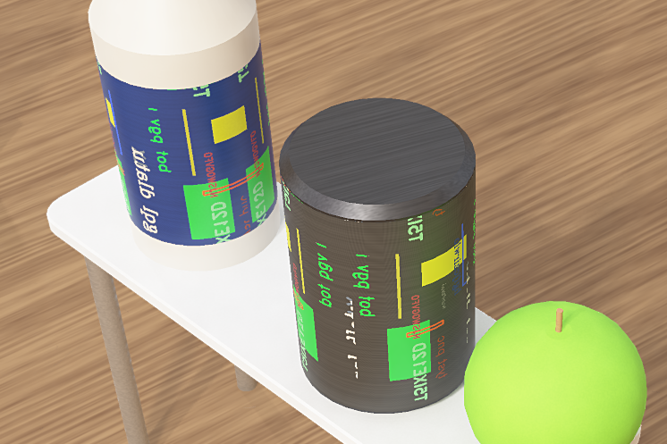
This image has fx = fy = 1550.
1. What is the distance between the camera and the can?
0.57 m
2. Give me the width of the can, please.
0.072 m
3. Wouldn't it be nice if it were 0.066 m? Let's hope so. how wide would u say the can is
0.072 m
